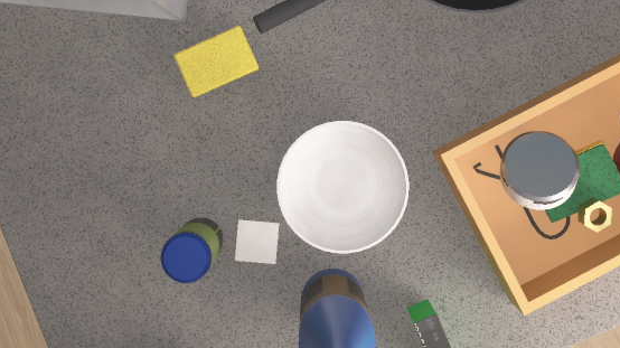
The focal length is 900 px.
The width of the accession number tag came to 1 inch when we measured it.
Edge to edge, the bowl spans 6 inches.
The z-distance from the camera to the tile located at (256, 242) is 42 inches.
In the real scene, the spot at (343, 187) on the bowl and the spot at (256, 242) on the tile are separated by 5 inches, point to point.
